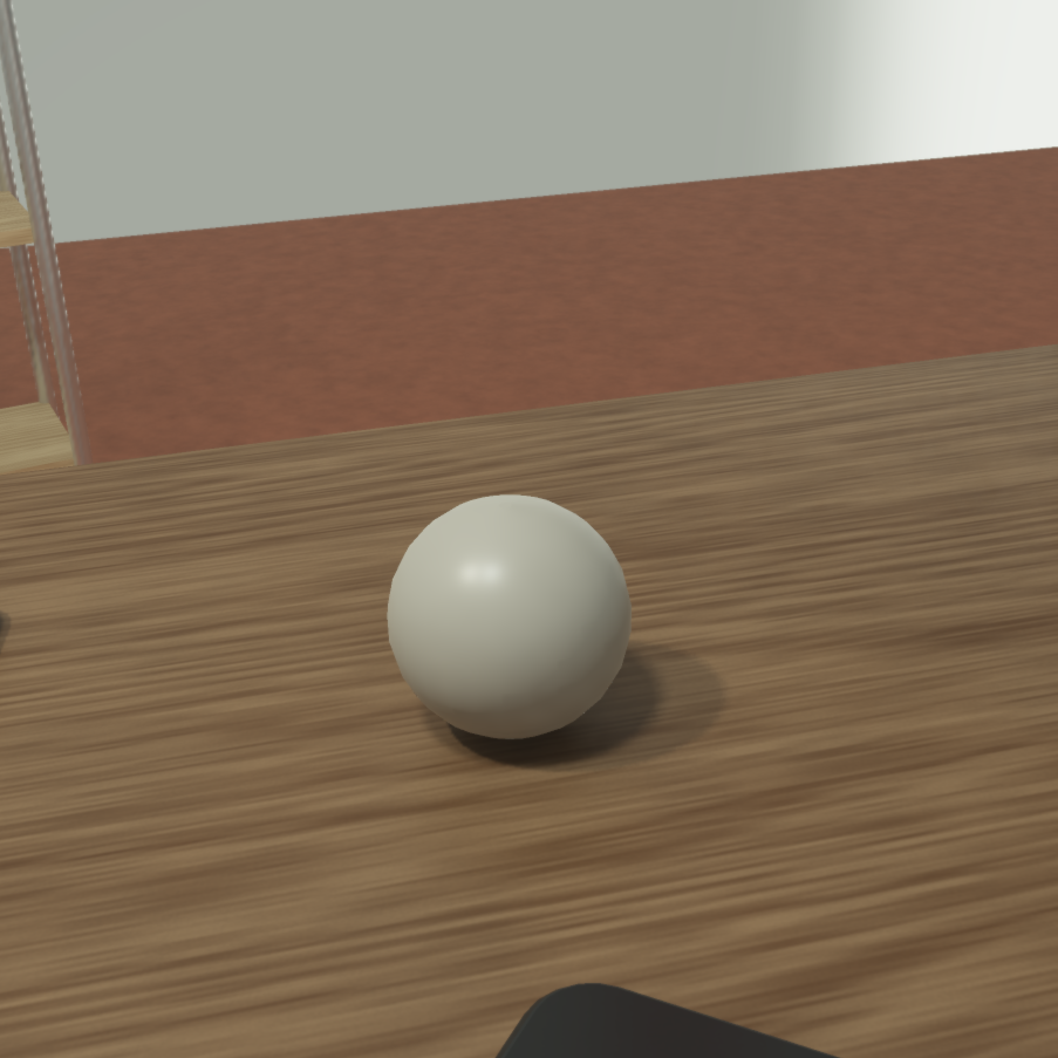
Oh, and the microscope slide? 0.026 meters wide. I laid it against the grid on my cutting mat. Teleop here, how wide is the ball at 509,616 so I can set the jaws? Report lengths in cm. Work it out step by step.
Depth ≈ 27.3 cm
Opposite edges: (388, 616), (630, 616)
Size in pixels = 630 - 388 = 242 px
Focal length ≈ 1460 px
Actual size = depth * size in pixels / focal length = 27.3 * 242 / 1460 = 4.5 cm
